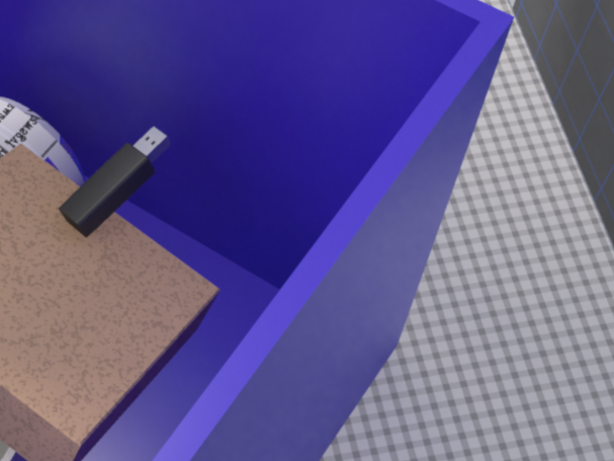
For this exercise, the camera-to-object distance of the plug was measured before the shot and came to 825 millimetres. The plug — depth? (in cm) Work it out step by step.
Distance from the camera ≈ 82.5 cm (given)
Answer: 82.5 cm
